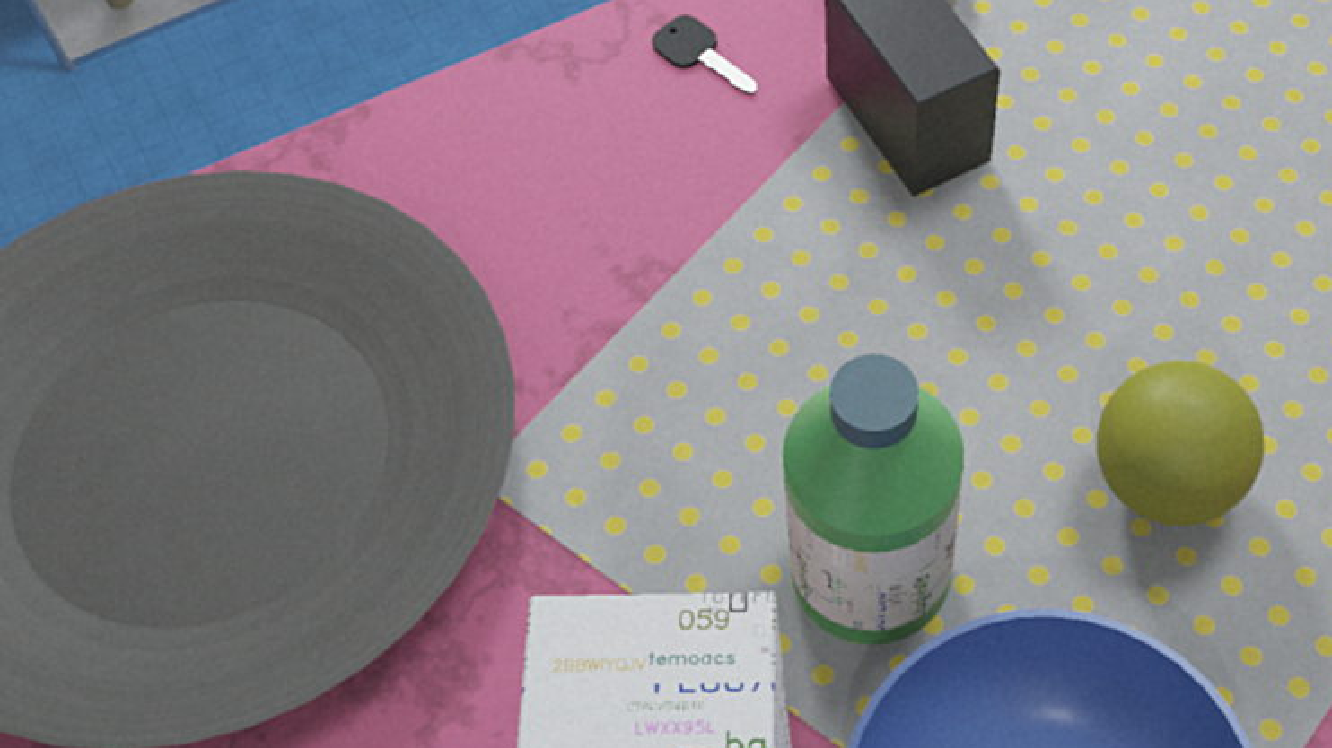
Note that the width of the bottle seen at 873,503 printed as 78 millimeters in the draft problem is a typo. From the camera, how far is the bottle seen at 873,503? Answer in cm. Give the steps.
Physical span ~ 6.1 cm
Endpoints: (785, 498), (959, 498)
Span in the image = 959 - 785 = 174 px
Focal length ~ 1750 px
Depth = focal length * physical span / span in the image = 1750 * 6.1 / 174 = 61.4 cm
